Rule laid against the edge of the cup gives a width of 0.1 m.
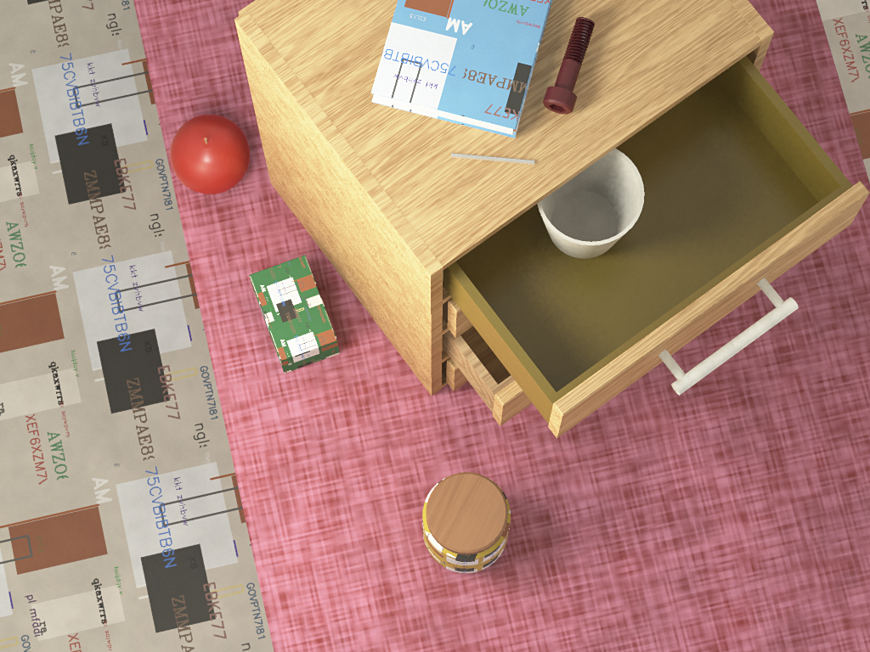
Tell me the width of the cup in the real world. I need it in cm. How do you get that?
Physical size ≈ 10.0 cm (given)
No estimate is needed, so the answer is 10.0 cm.
